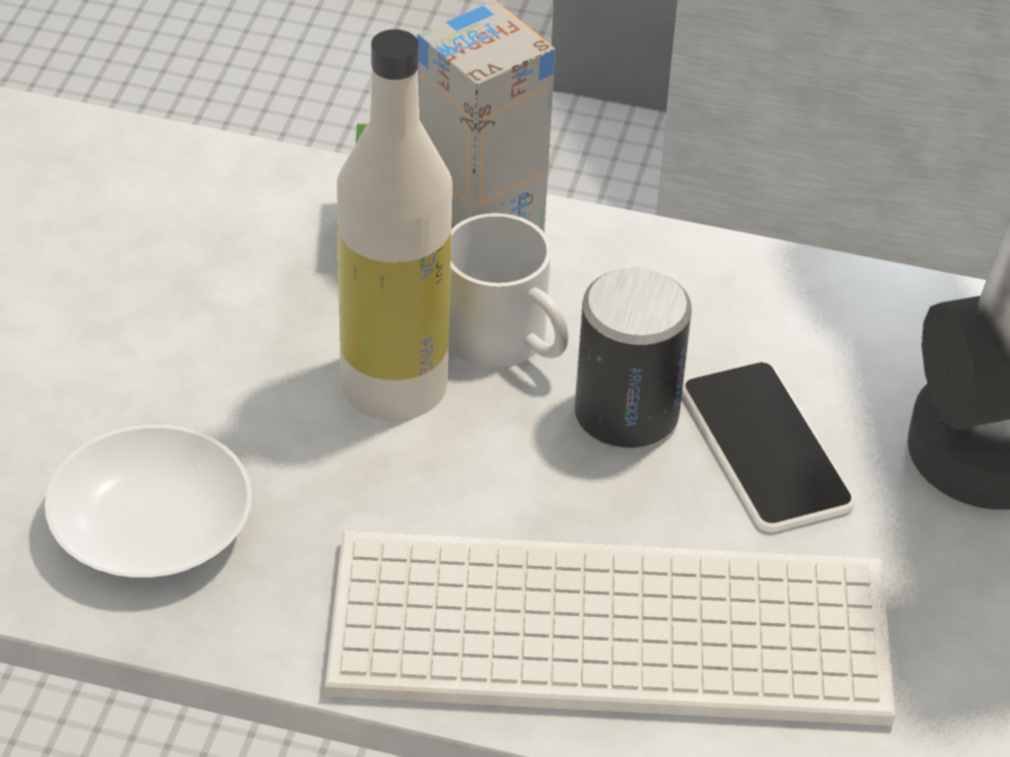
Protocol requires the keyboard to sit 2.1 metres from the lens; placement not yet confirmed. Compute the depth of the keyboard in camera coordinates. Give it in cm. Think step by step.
True size ≈ 35.6 cm
Edge pixels: (334, 613), (887, 642)
Size in the image = √((887 - 334)² + (642 - 613)²) = 554 px
Focal length ≈ 2540 px
Distance = focal length × true size / size in the image = 2540 × 35.6 / 554 = 163.2 cm
